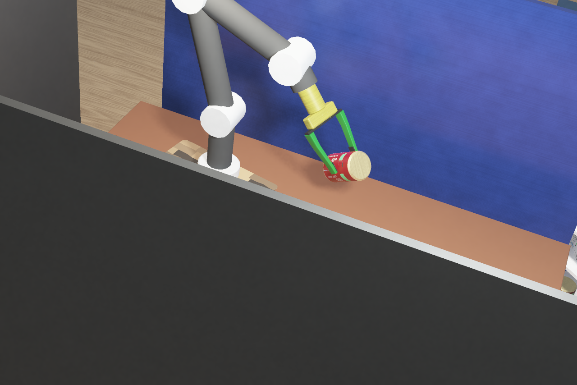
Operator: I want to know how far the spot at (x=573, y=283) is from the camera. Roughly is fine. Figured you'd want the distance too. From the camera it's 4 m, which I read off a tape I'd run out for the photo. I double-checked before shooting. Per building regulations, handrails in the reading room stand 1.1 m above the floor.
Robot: 4 m
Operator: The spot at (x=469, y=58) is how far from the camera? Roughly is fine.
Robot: roughly 2.8 m
